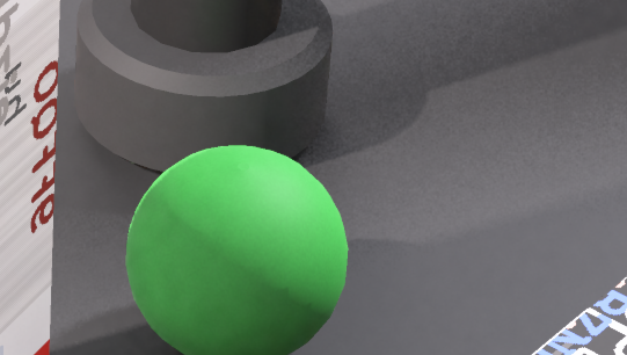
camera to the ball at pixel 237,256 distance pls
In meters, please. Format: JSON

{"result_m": 0.803}

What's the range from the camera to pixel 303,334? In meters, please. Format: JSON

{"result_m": 0.82}

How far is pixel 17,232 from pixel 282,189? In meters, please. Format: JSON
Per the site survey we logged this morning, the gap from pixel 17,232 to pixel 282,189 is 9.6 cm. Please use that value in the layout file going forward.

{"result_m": 0.096}

